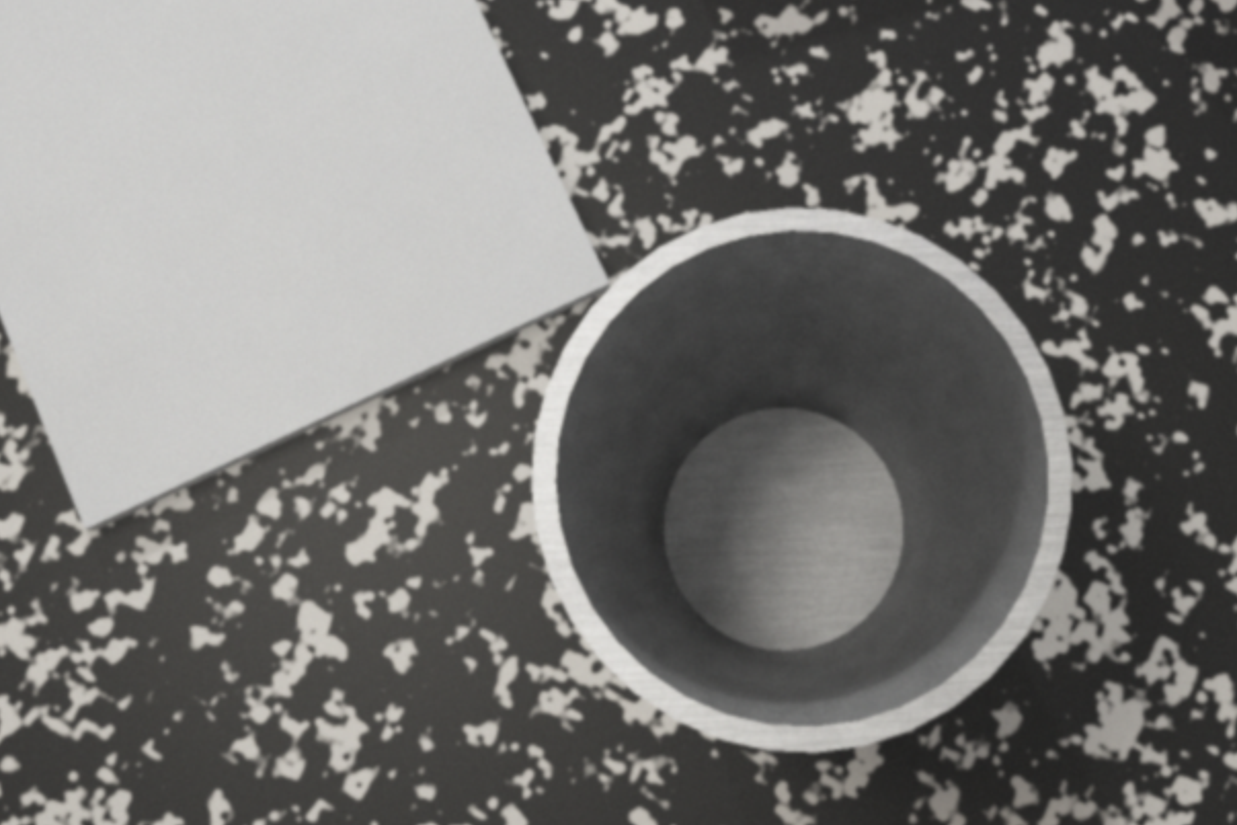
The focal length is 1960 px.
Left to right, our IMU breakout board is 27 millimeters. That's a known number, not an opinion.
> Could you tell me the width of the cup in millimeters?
69
